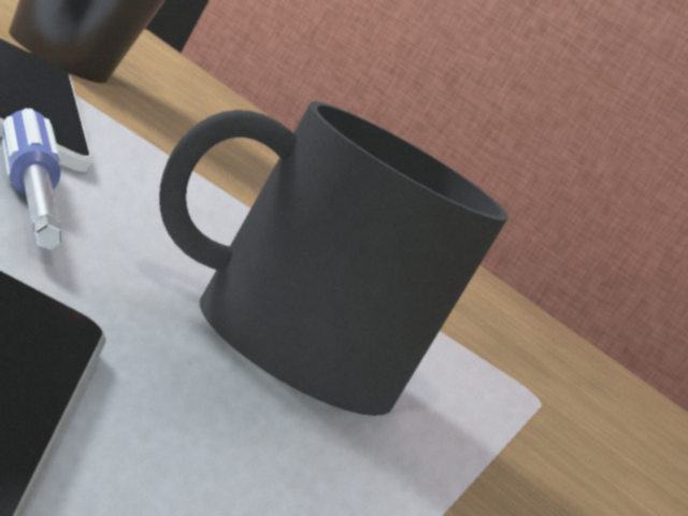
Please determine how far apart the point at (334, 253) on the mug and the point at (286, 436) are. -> 71 mm.
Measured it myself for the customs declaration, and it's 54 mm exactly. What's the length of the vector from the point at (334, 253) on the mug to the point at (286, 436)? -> 54 mm.
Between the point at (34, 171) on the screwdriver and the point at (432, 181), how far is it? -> 117 mm.
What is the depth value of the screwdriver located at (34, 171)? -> 417 mm.
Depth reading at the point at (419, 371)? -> 480 mm.
